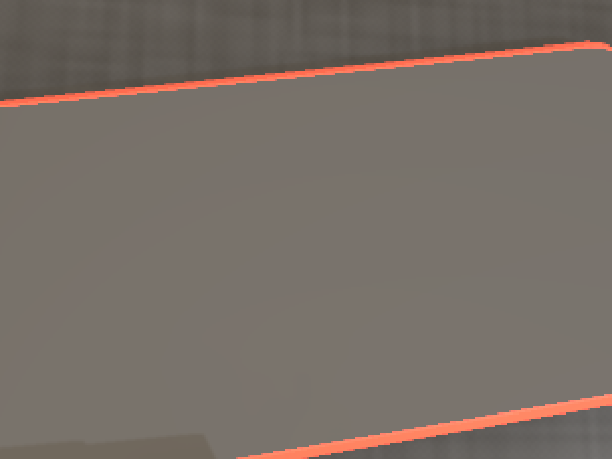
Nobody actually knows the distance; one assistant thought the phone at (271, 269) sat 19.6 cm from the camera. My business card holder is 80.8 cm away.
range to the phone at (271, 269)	20.3 cm.
